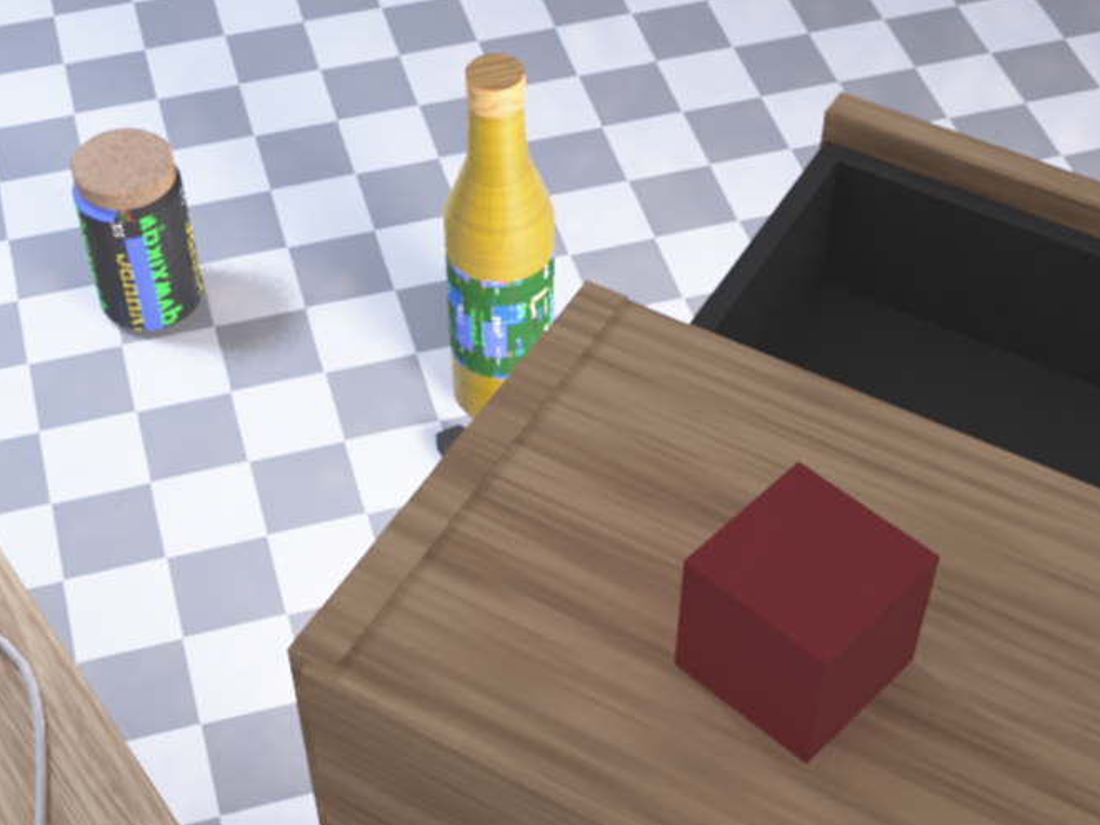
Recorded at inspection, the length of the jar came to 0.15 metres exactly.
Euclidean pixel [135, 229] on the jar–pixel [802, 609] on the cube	0.921 metres
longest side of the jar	0.15 metres
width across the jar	0.076 metres
